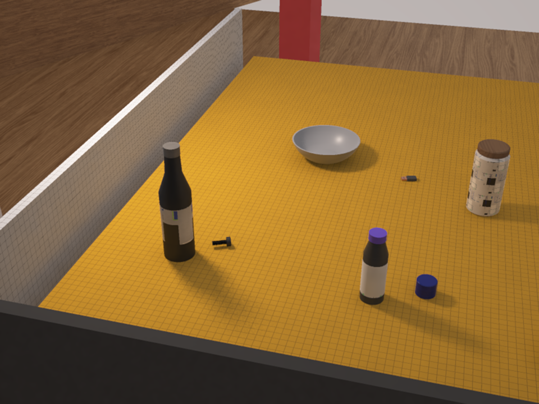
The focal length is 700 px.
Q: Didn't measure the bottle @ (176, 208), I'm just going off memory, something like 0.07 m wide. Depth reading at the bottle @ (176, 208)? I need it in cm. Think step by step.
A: Actual span ≈ 5.7 cm
Endpoints: (159, 203), (191, 200)
Apparent span = √((191 − 159)² + (203 − 200)²) = 32 px
Distance = focal length × actual span / apparent span = 700 × 5.7 / 32 = 124.7 cm
